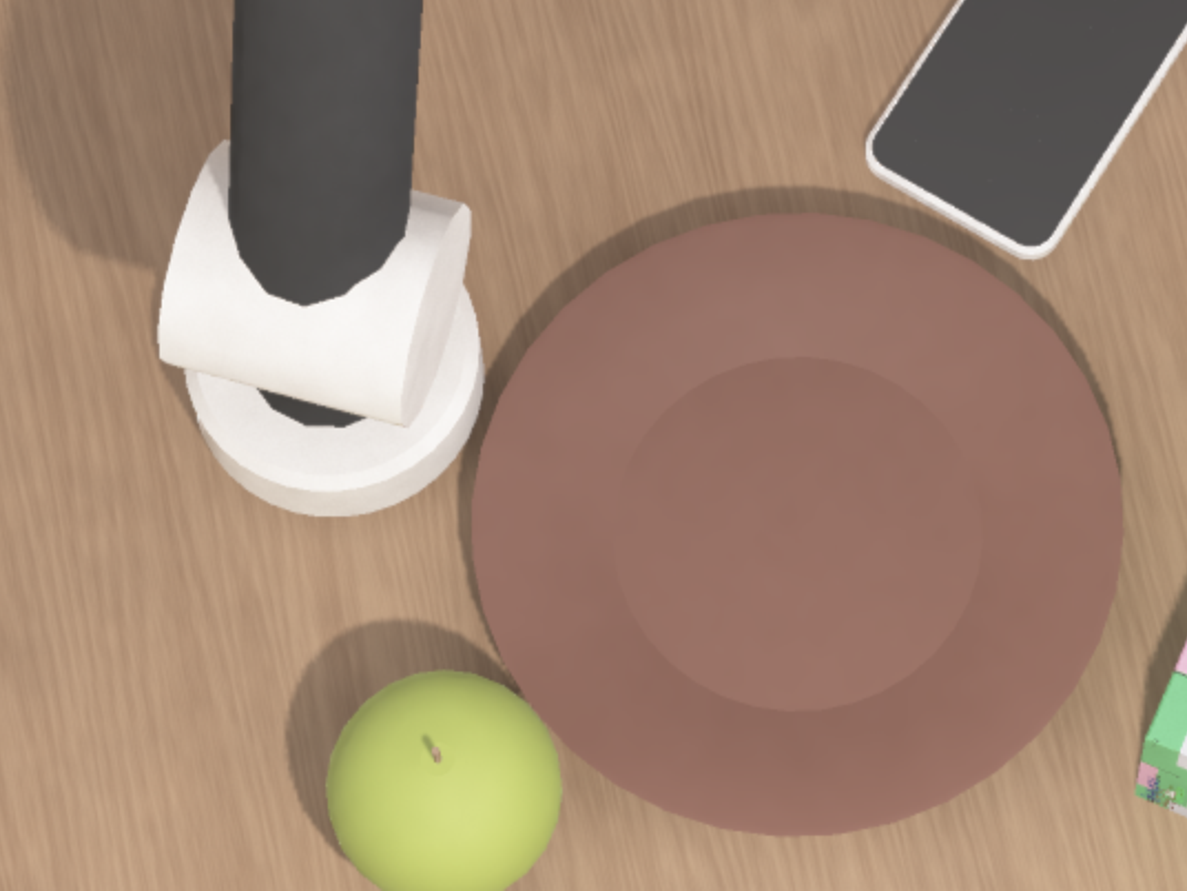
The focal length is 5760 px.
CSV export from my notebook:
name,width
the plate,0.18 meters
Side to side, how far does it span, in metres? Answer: 0.18 meters
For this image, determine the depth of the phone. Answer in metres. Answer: 1.66 meters.
